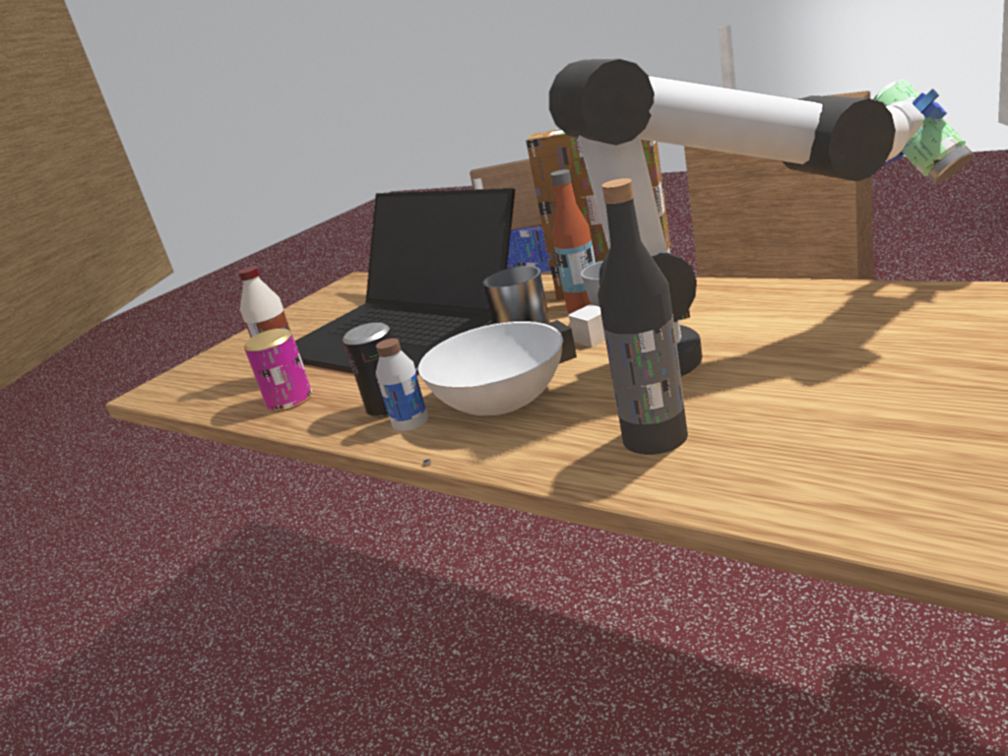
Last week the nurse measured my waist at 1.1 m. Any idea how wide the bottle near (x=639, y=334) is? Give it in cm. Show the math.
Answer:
Distance ≈ 84.6 cm
Opposite edges: (603, 322), (672, 311)
Size in pixels = √((672 − 603)² + (322 − 311)²) = 70 px
Focal length ≈ 800 px
True size = distance × size in pixels / focal length = 84.6 × 70 / 800 = 7.4 cm
